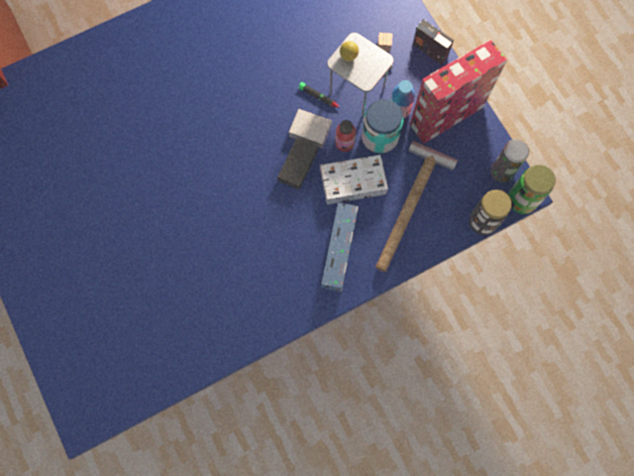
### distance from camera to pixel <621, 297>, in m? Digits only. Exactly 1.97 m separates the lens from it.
1.97

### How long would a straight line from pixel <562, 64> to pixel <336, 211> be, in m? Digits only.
1.15

